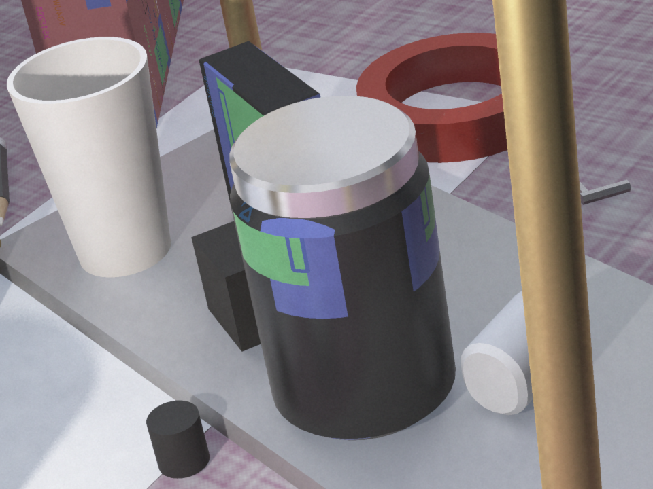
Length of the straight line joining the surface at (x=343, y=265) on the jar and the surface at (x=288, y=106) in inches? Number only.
3.1

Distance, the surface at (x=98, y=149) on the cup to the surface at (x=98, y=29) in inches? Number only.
7.3

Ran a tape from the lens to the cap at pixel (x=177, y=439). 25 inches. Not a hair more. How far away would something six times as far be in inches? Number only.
150

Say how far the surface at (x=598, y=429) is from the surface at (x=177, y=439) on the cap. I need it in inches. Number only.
6.7

